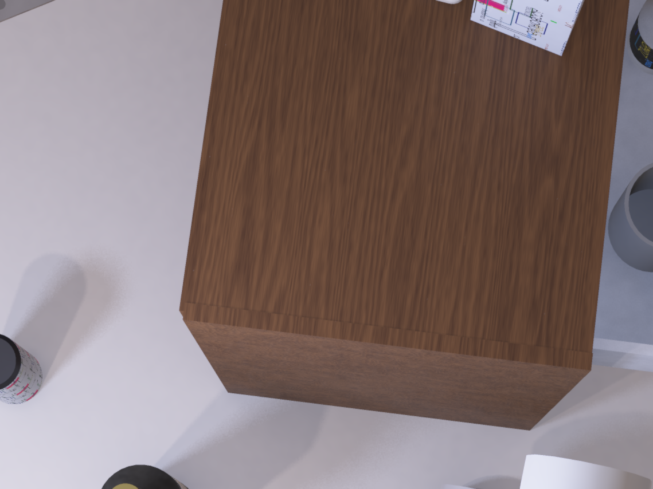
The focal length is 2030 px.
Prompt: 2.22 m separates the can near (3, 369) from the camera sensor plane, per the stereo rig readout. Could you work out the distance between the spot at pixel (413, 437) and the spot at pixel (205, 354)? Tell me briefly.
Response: I get 0.43 m.

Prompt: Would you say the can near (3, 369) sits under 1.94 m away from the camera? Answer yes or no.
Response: no

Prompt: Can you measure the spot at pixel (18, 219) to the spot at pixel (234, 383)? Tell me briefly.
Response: 0.36 m

